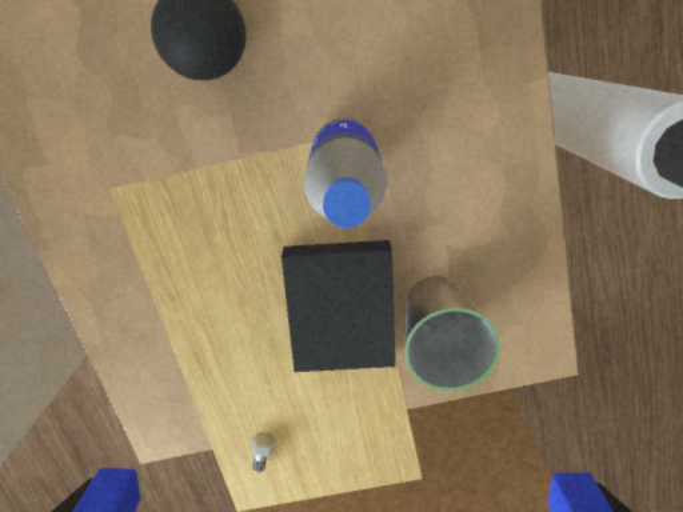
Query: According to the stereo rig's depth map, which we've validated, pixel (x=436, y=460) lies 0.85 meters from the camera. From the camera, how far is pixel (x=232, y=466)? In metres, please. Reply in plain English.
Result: The scene depth at pixel (x=232, y=466) is 0.54 meters.
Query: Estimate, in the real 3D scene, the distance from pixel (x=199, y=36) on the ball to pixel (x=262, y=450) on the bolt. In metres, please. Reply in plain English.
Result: Going straight from pixel (x=199, y=36) on the ball to pixel (x=262, y=450) on the bolt covers 0.36 meters.
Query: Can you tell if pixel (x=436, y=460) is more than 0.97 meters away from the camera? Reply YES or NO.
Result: NO
